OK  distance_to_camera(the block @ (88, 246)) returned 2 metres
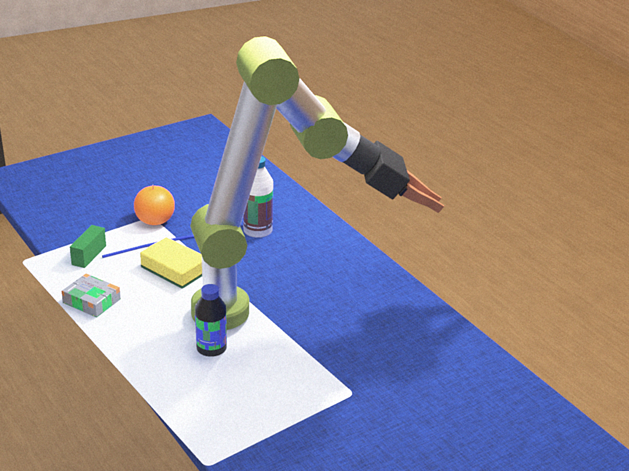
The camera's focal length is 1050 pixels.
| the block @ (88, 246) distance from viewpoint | 2 metres |
